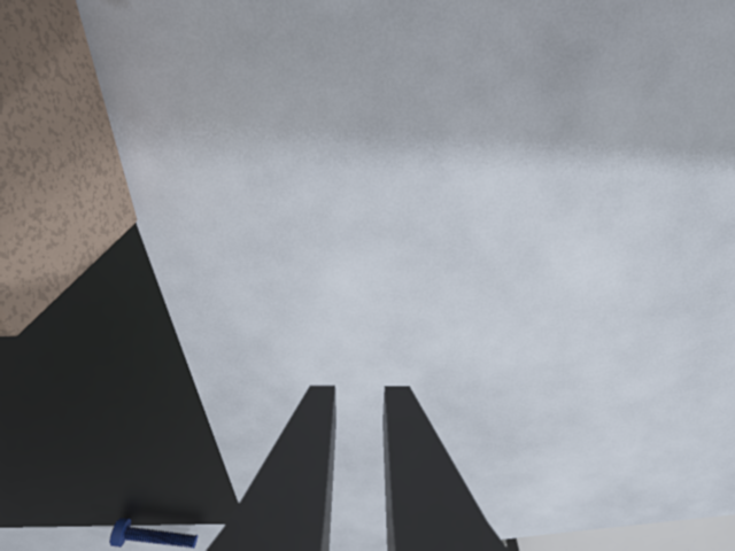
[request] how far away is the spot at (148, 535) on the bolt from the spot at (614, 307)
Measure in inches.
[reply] 11.4 inches.
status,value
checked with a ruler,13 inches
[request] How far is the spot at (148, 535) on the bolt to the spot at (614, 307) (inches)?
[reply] 13 inches.
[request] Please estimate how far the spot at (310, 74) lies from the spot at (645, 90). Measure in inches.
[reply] 4.9 inches.
